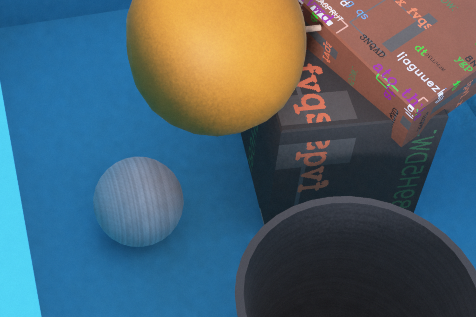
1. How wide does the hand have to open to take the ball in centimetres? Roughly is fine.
4cm.
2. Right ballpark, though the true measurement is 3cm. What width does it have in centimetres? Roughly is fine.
3cm.
